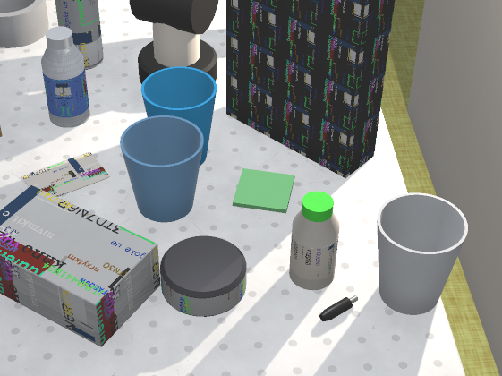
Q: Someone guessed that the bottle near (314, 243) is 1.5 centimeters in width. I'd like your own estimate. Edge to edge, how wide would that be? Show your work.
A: Distance ≈ 92.3 cm
Opposite edges: (291, 238), (337, 242)
Span in pixels = √((337 − 291)² + (242 − 238)²) = 46 px
Focal length ≈ 950 px
True span = distance × span in pixels / focal length = 92.3 × 46 / 950 = 4.5 cm
